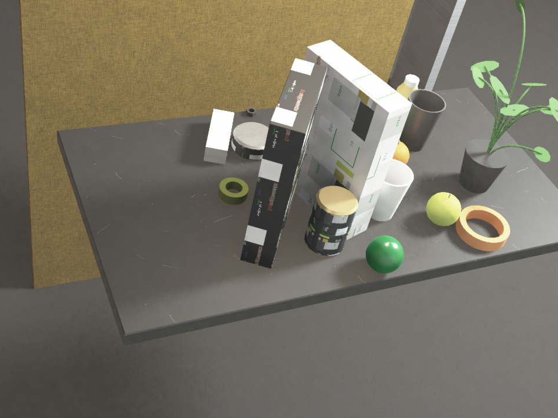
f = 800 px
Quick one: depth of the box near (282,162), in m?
1.21
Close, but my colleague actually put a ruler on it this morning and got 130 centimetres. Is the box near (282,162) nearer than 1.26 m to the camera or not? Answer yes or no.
No.
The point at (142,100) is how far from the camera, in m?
2.11
